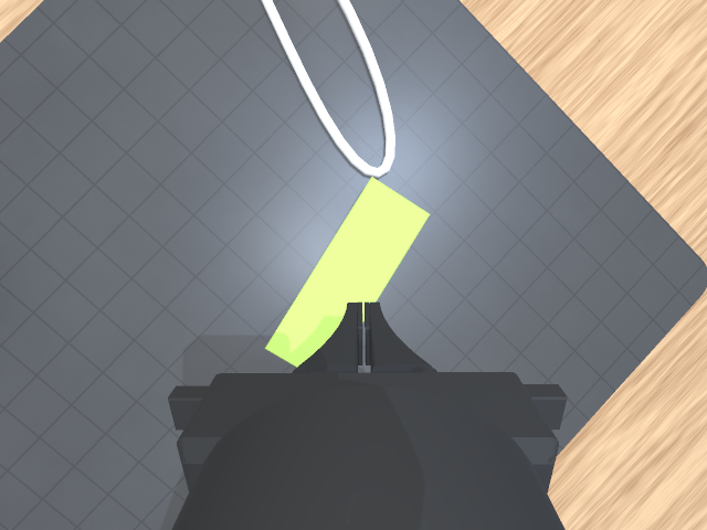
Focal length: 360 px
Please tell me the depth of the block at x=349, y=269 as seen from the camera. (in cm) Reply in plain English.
The camera is 20 centimetres from the block at x=349, y=269.

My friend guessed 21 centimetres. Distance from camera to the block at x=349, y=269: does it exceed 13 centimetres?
yes

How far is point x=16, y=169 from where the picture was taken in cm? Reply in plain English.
I'd say 20 centimetres.

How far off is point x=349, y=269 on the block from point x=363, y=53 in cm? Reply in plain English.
That's roughly 13 centimetres.

